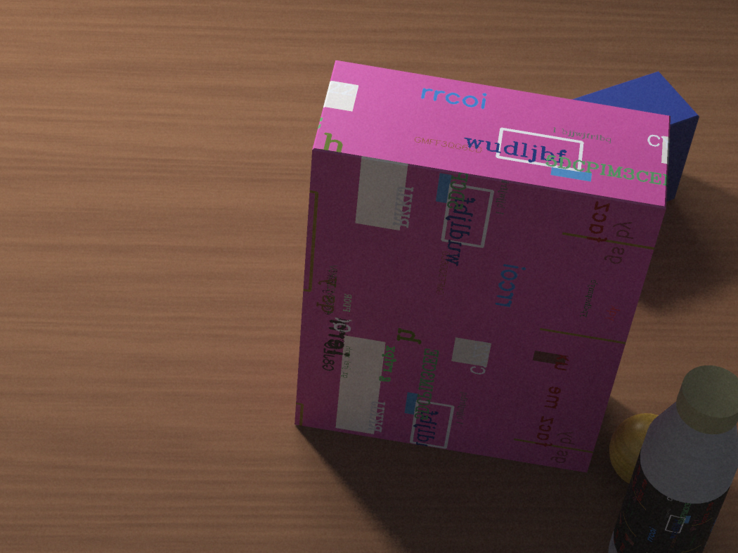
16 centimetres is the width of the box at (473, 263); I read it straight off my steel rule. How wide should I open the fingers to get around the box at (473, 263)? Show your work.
Physical span = 16.0 cm, as given
No estimate is needed, so the answer is 16.0 cm.
